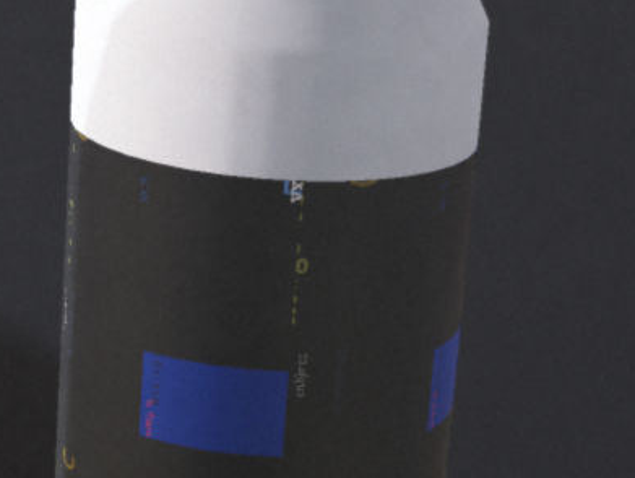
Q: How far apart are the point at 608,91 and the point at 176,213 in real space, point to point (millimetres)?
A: 473
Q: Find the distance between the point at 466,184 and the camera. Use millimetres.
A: 369
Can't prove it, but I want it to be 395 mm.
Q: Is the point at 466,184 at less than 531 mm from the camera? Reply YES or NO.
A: YES
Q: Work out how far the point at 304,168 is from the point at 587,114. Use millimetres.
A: 472
